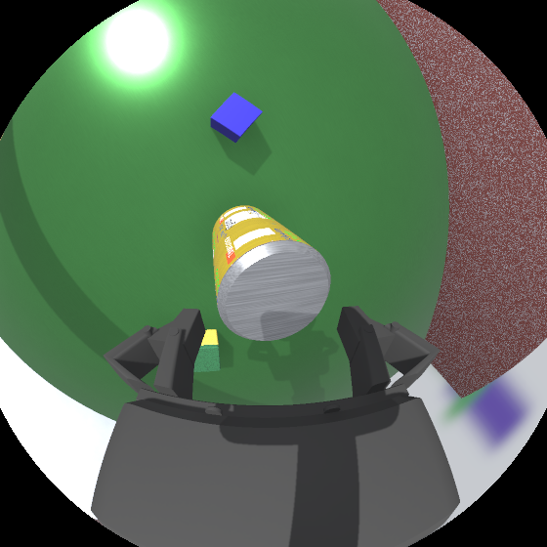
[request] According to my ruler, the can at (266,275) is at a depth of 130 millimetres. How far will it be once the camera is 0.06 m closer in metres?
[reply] 0.07
